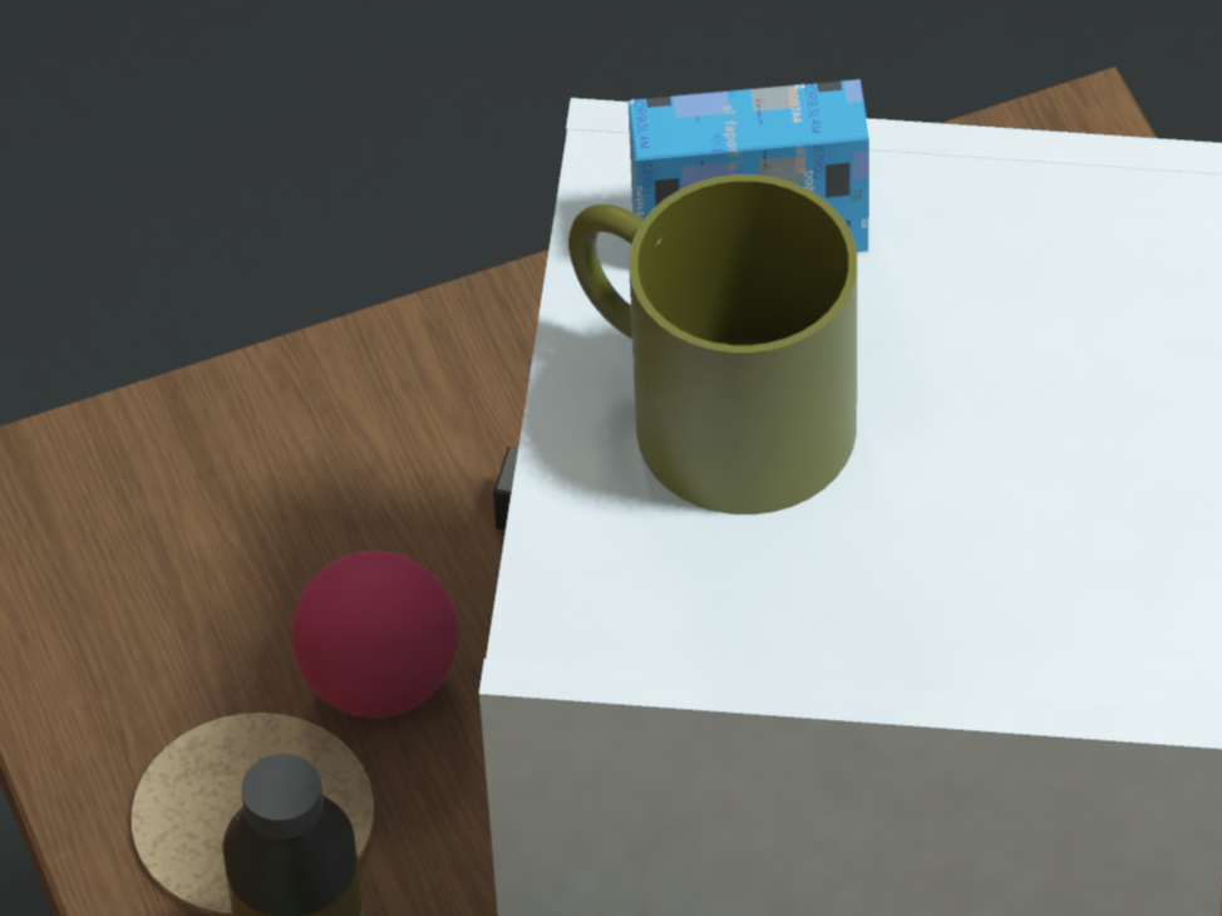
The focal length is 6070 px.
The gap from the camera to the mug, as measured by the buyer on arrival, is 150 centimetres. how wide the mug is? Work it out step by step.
Distance from the camera ≈ 150.0 cm (from the question)
Opposite edges: (634, 369), (856, 319)
Apparent size = √((856 - 634)² + (369 - 319)²) = 228 px
True size = distance from the camera · apparent size / focal length = 150.0 · 228 / 6070 = 5.6 cm
